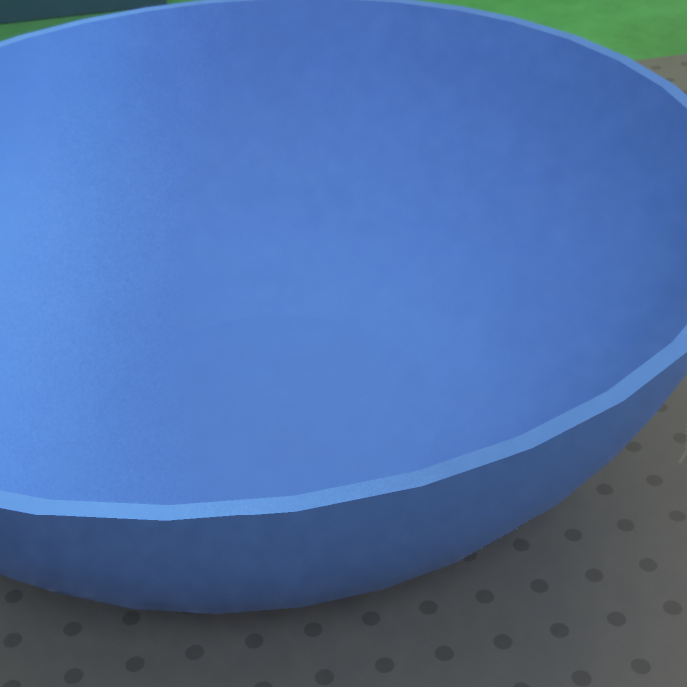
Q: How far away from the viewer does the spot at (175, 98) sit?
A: 303 millimetres.
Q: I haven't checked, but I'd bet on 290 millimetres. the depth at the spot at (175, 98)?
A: 303 millimetres.
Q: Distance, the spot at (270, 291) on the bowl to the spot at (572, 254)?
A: 80 millimetres.
